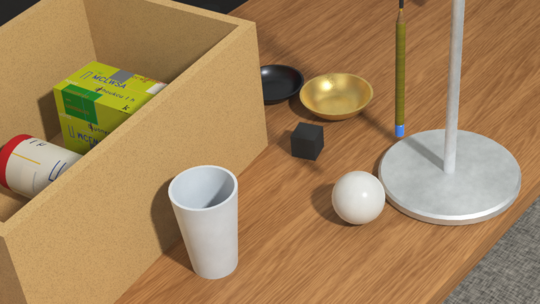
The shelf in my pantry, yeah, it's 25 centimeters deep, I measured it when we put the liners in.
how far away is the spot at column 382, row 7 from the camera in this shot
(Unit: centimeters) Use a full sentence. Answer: The range from the camera to the spot at column 382, row 7 is 133.6 centimeters.
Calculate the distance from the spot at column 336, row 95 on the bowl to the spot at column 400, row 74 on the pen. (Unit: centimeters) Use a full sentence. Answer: Measured in 3D, the distance from the spot at column 336, row 95 on the bowl to the spot at column 400, row 74 on the pen is 32.6 centimeters.
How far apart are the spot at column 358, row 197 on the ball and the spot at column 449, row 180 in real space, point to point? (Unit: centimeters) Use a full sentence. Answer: Between the spot at column 358, row 197 on the ball and the spot at column 449, row 180, the distance is 12.3 centimeters.
